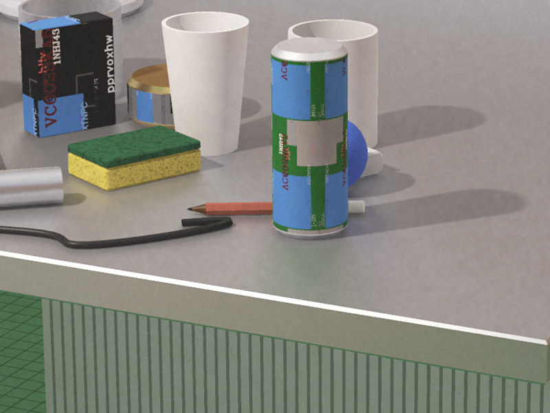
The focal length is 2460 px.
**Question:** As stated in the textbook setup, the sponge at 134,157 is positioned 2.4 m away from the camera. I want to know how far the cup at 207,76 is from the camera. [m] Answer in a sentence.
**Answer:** The depth is 2.47 m.

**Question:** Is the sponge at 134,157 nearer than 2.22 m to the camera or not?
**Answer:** no

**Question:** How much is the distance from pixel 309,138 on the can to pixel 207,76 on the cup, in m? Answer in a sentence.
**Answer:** I get 0.28 m.

